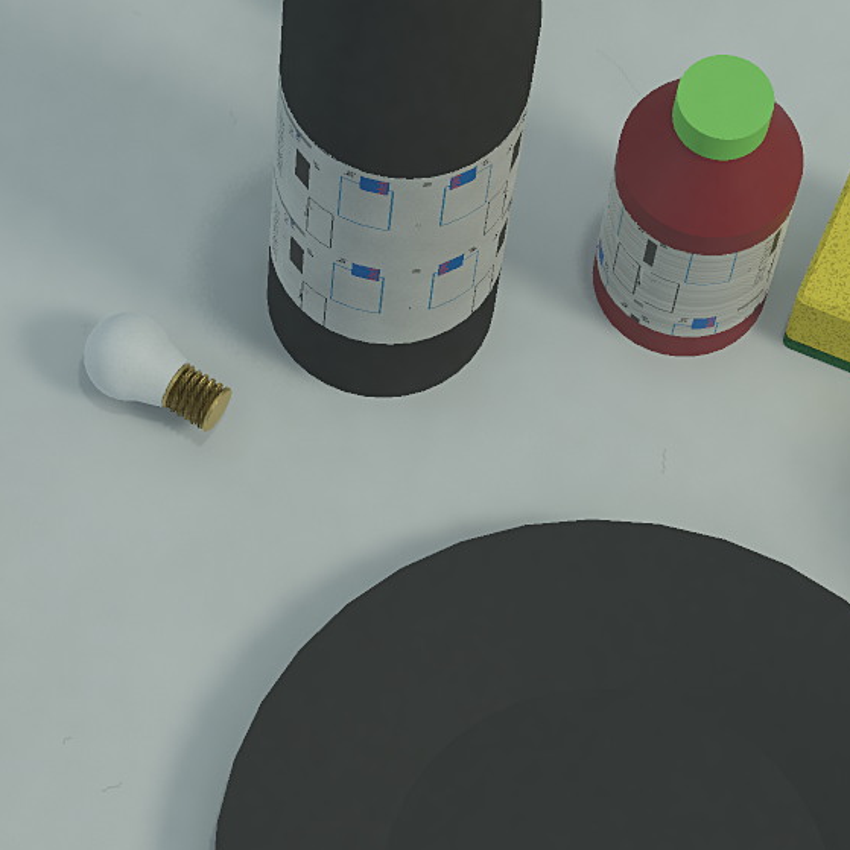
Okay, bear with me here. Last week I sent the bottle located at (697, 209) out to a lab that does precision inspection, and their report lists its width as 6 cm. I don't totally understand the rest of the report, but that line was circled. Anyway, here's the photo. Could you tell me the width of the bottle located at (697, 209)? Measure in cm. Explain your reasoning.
Real size = 6.0 cm (given)
There's nothing to calculate: the width is 6.0 cm.
